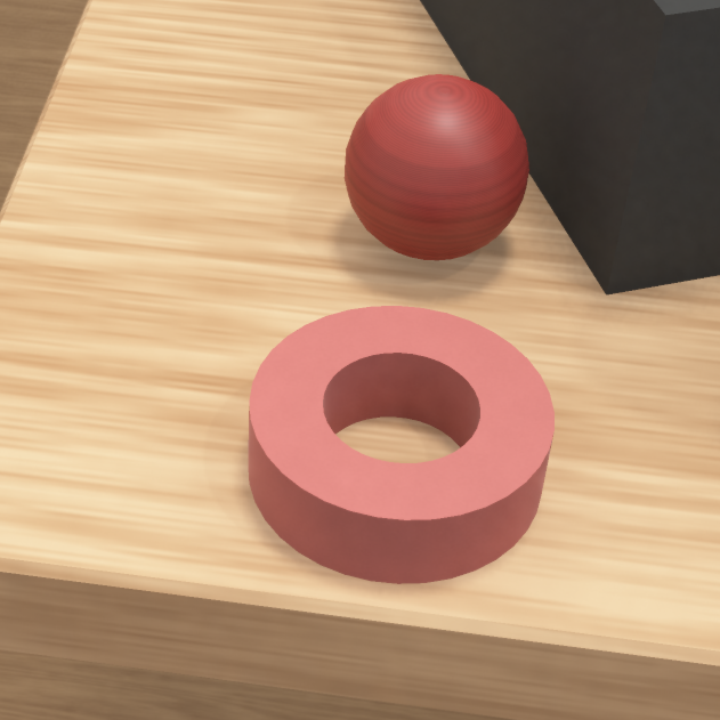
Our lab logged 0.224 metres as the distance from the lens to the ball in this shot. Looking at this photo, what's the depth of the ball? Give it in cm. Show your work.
Distance from the camera = 22.4 cm (your figure)
Answer: 22.4 cm
